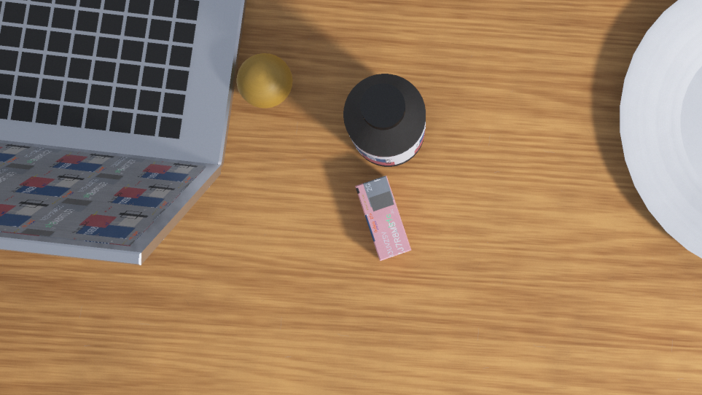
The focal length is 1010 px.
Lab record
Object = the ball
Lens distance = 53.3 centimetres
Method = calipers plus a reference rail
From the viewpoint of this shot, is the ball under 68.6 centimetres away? Yes.
